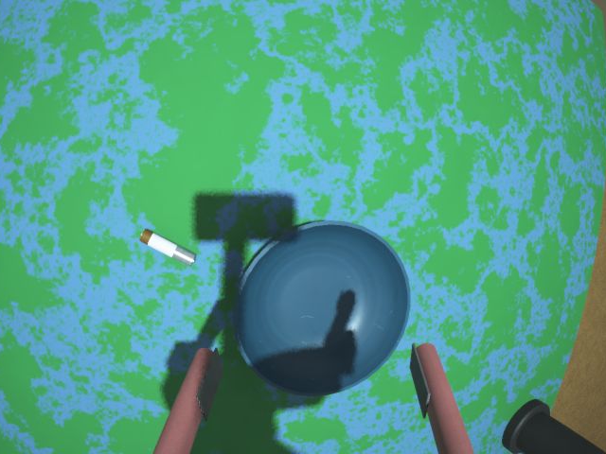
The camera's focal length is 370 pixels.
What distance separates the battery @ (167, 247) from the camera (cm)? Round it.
26cm

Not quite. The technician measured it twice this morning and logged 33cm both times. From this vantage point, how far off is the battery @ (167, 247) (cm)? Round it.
33cm

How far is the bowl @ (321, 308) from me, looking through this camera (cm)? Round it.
39cm

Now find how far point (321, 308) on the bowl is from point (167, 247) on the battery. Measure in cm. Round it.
17cm

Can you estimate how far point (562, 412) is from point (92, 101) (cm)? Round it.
290cm

